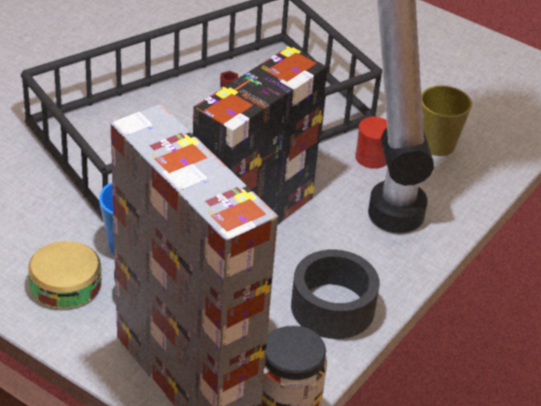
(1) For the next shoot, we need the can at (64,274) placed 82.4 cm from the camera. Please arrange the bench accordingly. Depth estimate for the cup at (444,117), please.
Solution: 165.5 cm
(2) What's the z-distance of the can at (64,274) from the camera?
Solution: 145.1 cm
